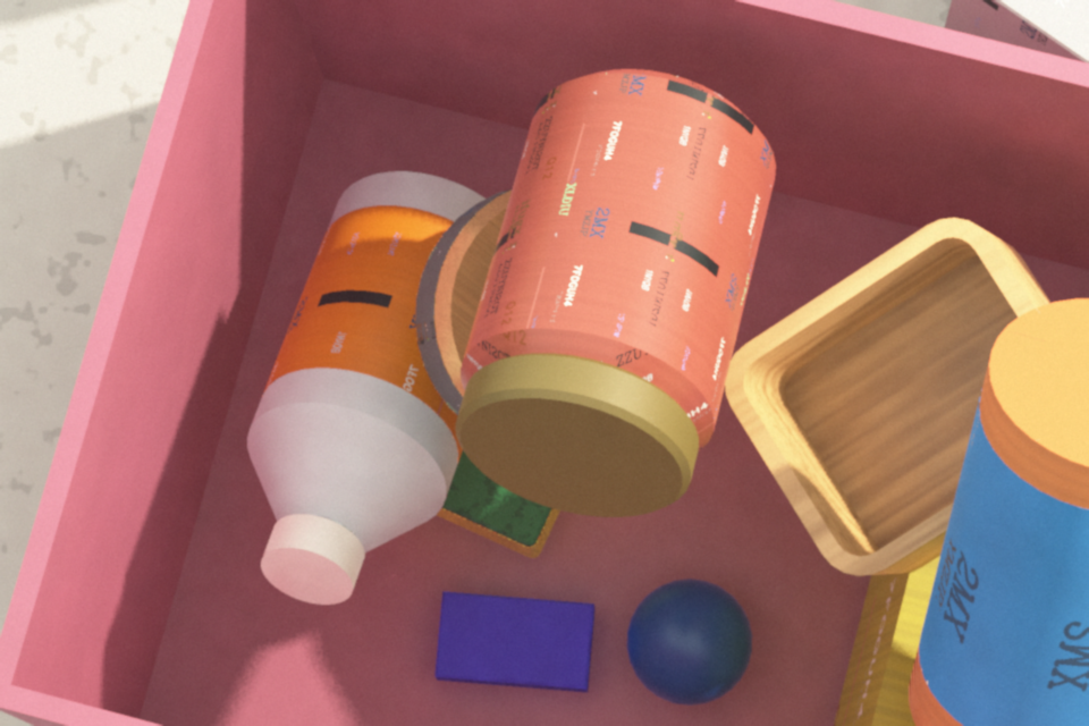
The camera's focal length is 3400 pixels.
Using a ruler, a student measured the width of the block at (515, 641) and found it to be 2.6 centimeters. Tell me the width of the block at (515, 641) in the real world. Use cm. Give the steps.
Real span ≈ 2.6 cm (your figure)
No estimate is needed, so the answer is 2.6 cm.
